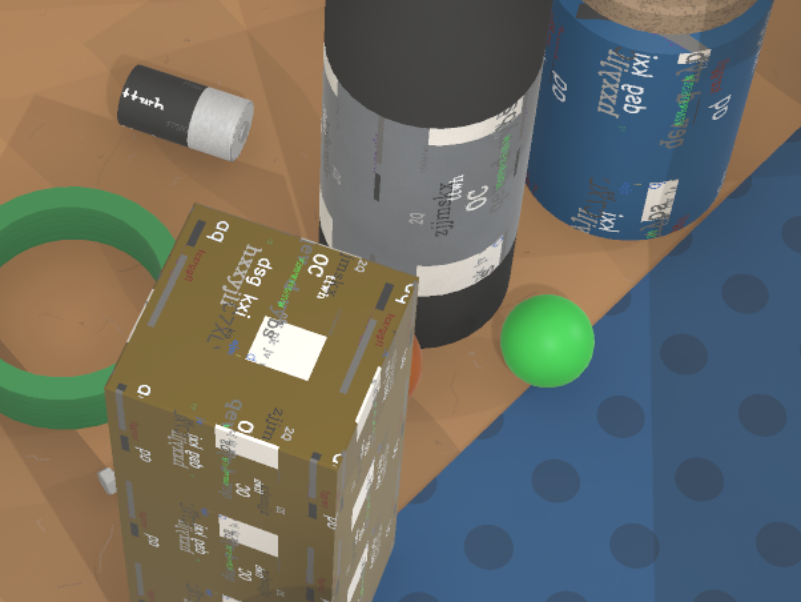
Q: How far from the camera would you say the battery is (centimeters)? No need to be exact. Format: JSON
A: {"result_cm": 98}
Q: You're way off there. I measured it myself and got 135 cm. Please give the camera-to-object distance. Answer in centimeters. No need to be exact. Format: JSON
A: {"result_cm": 135}
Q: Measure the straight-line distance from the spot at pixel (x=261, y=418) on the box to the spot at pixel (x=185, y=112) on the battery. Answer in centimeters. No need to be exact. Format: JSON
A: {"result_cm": 39}
